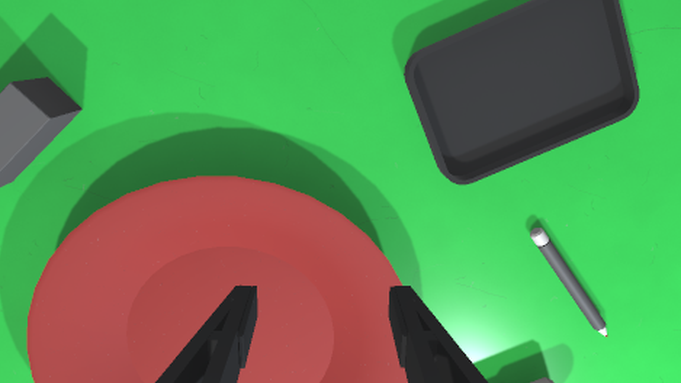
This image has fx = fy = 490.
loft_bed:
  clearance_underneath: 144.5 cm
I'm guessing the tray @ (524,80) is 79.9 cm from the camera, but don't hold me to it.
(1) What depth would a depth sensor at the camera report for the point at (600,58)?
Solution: about 24.1 cm
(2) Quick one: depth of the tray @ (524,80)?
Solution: about 24.2 cm
